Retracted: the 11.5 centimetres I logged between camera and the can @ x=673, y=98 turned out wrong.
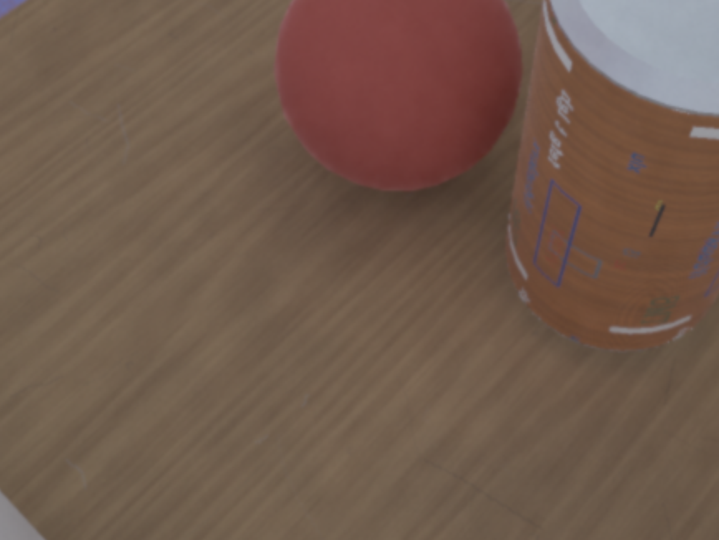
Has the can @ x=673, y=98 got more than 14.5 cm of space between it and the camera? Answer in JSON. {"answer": true}
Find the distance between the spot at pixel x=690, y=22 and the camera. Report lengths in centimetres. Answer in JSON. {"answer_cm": 18.5}
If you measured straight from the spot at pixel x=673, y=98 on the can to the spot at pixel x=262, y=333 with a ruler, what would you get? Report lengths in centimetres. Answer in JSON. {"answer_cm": 15.3}
